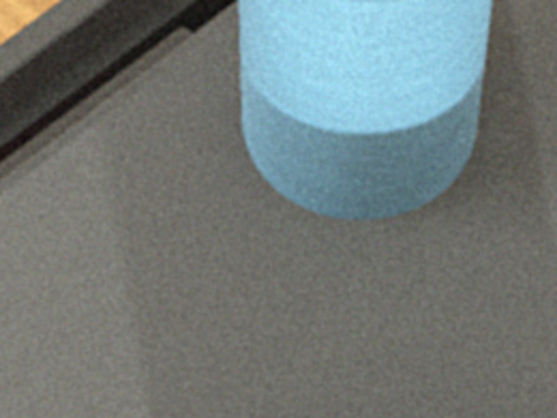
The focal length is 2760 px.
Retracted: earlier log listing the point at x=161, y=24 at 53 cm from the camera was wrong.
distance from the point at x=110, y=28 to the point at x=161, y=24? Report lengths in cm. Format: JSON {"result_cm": 2}
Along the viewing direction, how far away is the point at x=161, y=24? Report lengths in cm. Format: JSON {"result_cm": 100.1}
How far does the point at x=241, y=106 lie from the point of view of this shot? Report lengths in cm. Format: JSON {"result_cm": 76.6}
